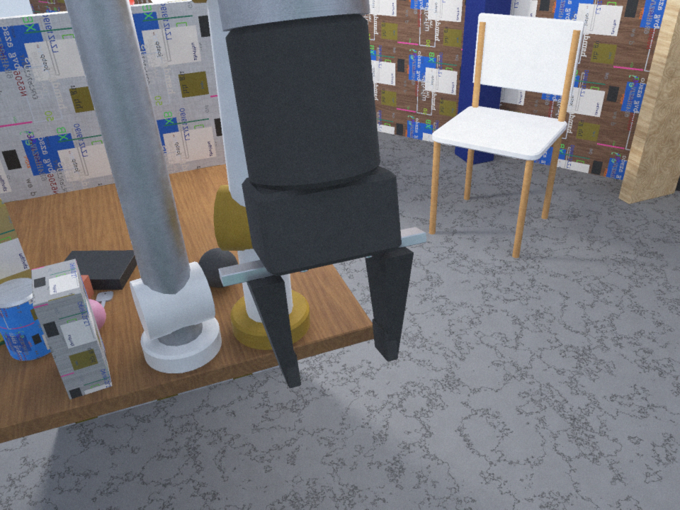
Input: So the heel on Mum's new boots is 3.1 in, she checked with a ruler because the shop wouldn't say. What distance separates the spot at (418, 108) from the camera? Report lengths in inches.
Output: 136.1 in.
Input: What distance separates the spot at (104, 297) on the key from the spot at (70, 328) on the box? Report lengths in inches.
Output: 10.2 in.
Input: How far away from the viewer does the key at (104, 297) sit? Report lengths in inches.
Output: 40.8 in.
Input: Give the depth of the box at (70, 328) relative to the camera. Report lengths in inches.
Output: 30.8 in.
